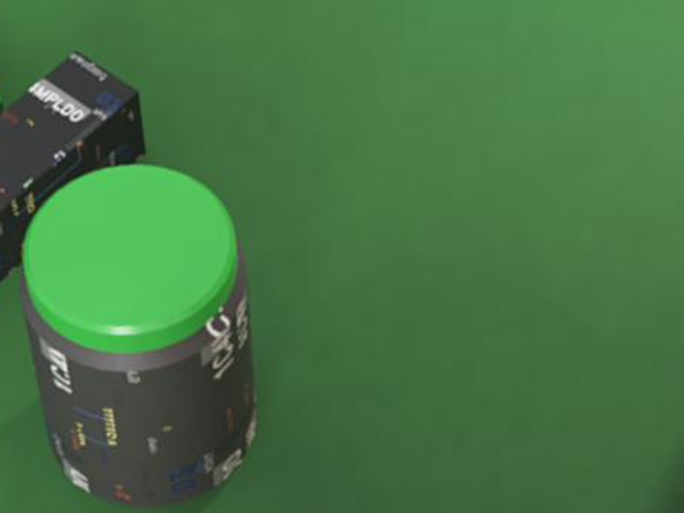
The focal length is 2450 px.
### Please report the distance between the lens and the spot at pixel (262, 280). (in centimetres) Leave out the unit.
101

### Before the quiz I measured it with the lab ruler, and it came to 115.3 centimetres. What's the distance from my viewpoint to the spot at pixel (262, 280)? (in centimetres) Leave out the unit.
115.3

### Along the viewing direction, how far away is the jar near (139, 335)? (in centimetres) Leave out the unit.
97.4

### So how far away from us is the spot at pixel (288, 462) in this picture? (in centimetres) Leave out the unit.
109.3

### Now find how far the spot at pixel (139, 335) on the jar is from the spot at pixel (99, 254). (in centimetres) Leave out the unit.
4.2

